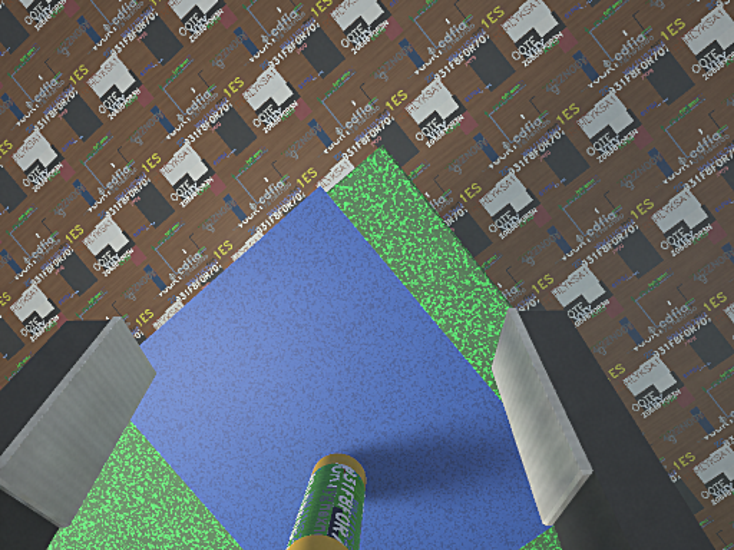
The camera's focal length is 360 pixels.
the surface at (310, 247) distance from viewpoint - 304 millimetres.
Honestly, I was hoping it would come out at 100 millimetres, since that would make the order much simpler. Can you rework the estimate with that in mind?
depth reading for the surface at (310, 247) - 304 millimetres.
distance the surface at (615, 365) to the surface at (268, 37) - 1333 millimetres.
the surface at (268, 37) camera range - 994 millimetres.
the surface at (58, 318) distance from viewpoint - 1106 millimetres.
